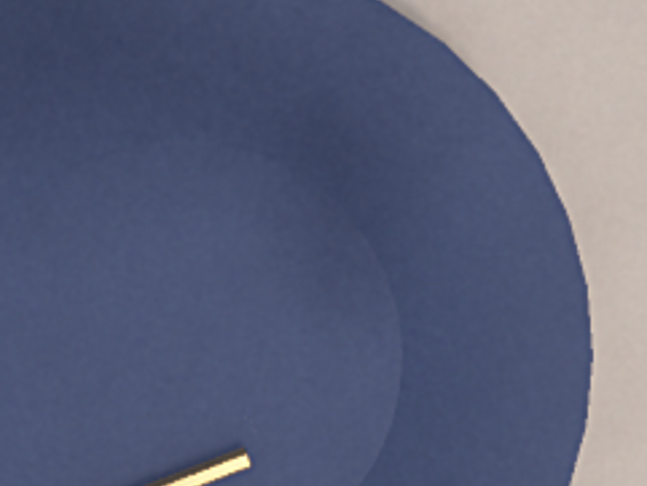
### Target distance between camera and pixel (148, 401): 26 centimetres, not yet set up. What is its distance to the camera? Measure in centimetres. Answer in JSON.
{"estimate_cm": 25}

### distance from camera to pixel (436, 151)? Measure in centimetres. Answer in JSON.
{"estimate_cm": 24.3}

